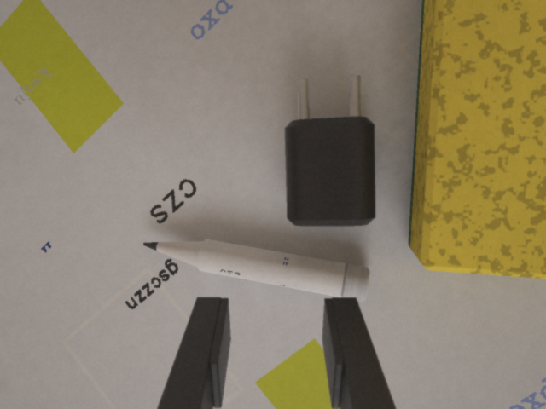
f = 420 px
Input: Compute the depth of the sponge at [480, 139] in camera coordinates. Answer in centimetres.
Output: 12.4
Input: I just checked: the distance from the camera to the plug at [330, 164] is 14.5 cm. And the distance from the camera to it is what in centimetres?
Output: 14.5
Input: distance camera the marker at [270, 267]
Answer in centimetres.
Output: 16.4
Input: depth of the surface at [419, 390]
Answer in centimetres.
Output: 17
